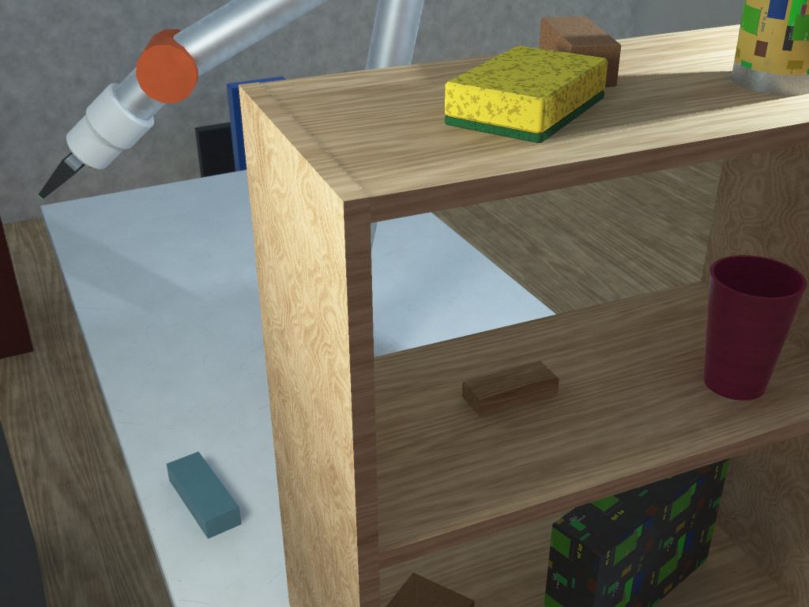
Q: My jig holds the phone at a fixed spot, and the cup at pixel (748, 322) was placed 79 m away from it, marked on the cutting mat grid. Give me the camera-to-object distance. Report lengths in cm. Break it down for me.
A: 79 m can't be right, so I'll go by the picture.
True span ≈ 6.9 cm
Edges: (707, 312), (785, 342)
Span in pixels = √((785 - 707)² + (342 - 312)²) = 84 px
Focal length ≈ 910 px
Depth = focal length × true span / span in pixels = 910 × 6.9 / 84 = 74.8 cm
